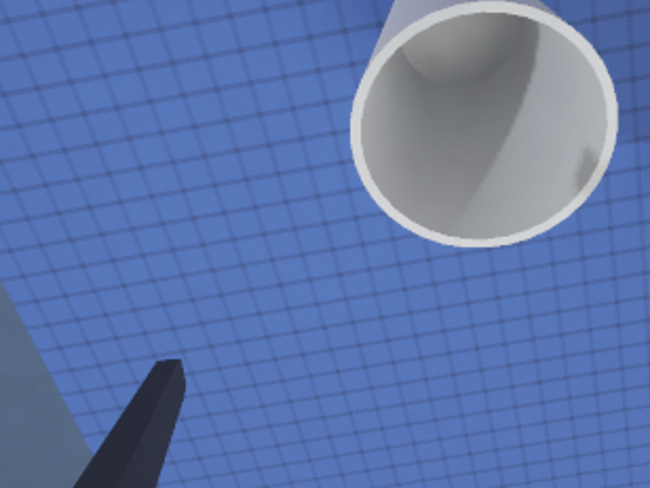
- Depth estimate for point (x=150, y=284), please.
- Around 0.403 m.
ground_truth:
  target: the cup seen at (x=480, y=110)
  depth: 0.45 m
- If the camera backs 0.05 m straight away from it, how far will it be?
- It works out to 0.5 m.
